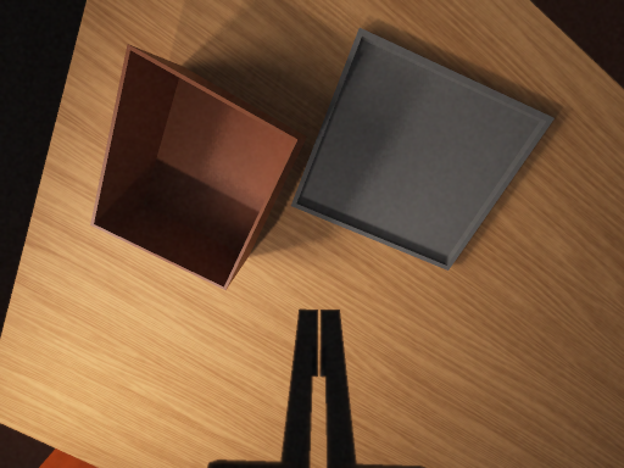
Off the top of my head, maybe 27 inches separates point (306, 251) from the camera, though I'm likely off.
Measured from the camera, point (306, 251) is 15 inches away.
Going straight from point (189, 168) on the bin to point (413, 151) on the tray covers 11 inches.
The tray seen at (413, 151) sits 12 inches from the camera.
